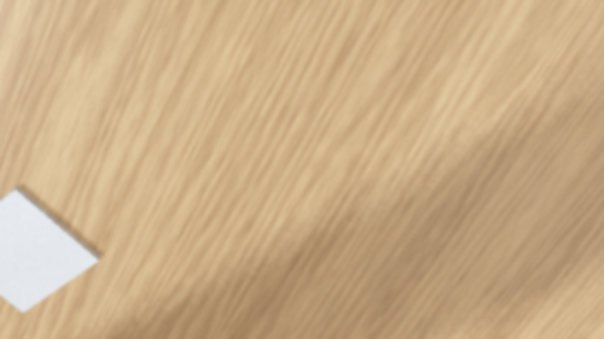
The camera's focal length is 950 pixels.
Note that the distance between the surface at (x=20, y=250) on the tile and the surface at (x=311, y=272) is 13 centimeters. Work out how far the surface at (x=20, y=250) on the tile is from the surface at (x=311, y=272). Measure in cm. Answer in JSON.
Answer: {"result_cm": 13}
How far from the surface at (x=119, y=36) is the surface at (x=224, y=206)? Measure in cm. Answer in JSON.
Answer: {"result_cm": 8.9}
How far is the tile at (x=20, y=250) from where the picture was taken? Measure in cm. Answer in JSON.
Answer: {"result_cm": 43}
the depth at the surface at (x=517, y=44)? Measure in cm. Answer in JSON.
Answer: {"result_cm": 37.7}
